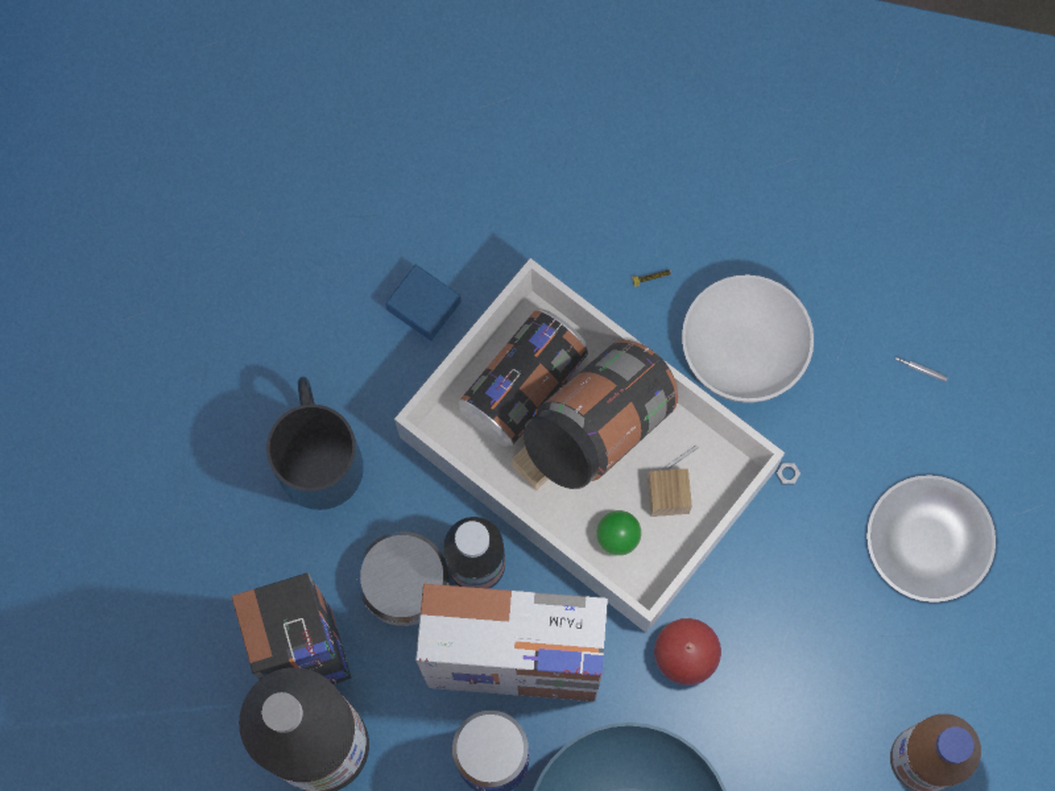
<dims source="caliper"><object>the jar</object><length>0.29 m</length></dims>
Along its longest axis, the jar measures 0.29 m.
